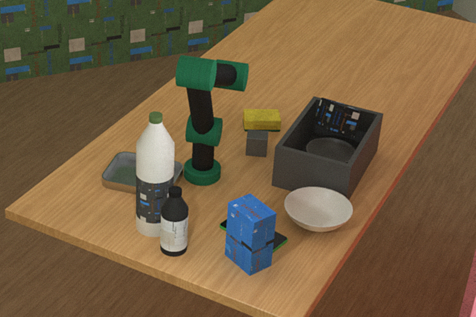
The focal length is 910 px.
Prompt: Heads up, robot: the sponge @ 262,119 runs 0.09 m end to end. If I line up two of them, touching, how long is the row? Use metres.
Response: 0.18

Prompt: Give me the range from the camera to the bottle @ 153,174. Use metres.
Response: 1.7

